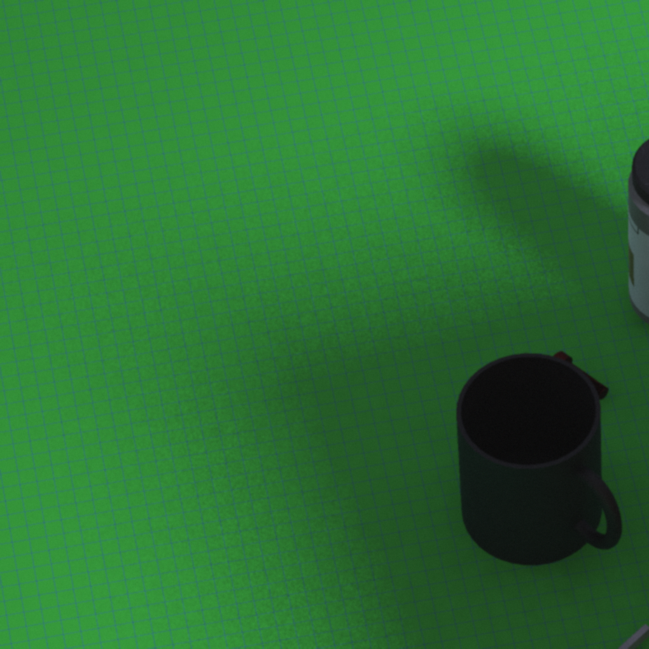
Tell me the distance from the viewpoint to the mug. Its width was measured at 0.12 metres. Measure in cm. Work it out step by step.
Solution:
Physical size = 12.0 cm (from the question)
Endpoints: (459, 472), (600, 446)
Size in pixels = sqrt((600 - 459)^2 + (472 - 446)^2) = 143 px
Focal length ≈ 5050 px
Depth = focal length * physical size / size in pixels = 5050 * 12.0 / 143 = 423.8 cm
